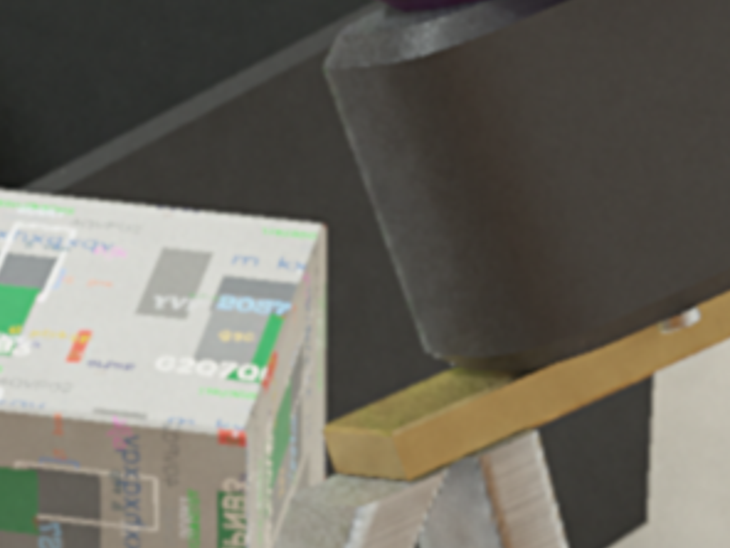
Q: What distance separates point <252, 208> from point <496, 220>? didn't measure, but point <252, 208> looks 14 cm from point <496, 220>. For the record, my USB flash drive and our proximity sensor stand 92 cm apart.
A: ~51 cm
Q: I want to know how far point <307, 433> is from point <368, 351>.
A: ~20 cm
